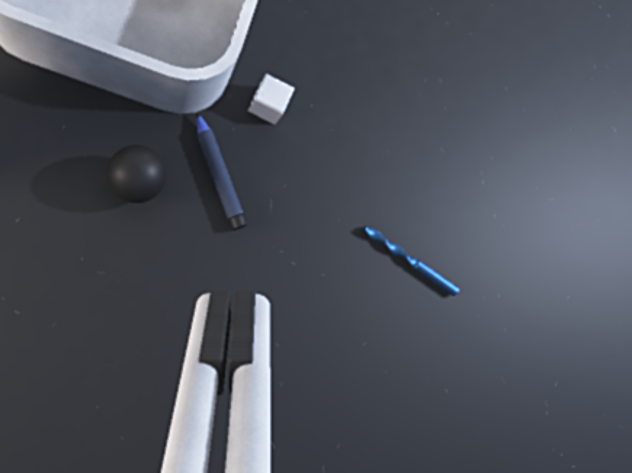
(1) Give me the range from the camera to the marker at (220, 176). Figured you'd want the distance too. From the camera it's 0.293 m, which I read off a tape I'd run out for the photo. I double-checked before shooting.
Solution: 0.293 m
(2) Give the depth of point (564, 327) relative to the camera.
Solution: 0.367 m
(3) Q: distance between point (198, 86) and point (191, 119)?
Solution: 0.037 m
